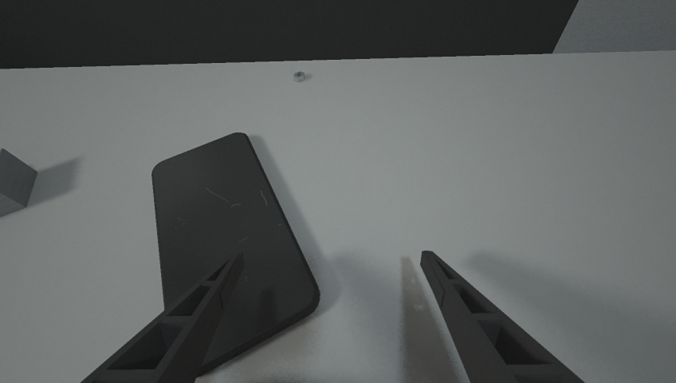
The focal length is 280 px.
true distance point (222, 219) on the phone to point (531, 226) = 17 centimeters
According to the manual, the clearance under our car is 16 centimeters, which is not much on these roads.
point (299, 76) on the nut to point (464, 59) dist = 15 centimeters
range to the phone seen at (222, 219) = 16 centimeters
